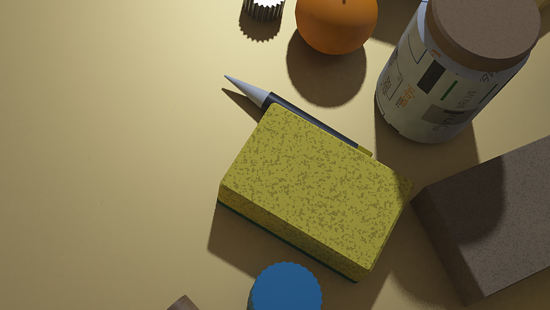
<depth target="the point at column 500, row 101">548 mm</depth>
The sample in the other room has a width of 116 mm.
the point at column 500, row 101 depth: 548 mm
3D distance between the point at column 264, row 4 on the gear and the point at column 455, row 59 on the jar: 169 mm
